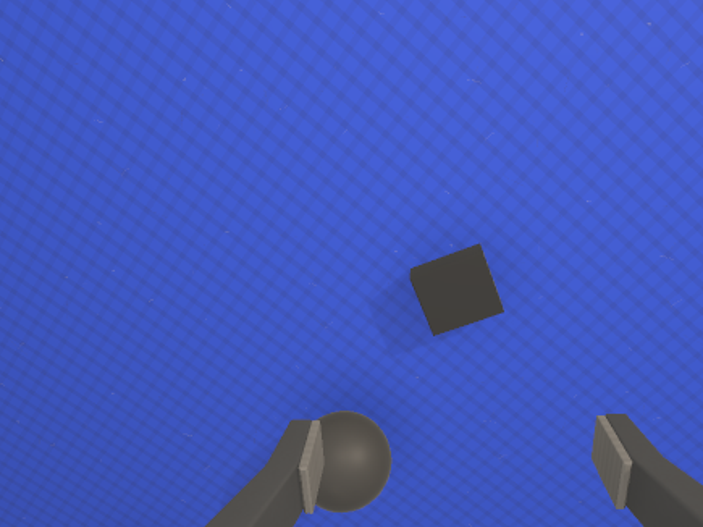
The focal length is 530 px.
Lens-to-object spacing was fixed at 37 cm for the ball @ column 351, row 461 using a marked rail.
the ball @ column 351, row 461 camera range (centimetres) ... 37
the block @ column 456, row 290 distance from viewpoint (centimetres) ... 36.3
